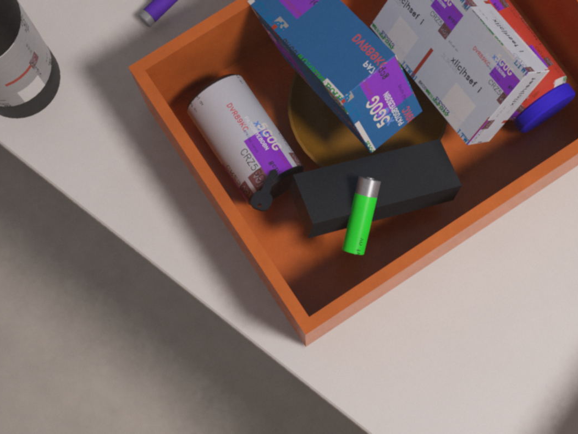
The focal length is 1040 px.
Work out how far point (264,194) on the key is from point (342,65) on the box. 15.1 cm.
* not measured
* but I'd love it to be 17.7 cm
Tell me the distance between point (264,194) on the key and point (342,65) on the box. 15.1 cm.
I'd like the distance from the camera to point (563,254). 105.5 cm.
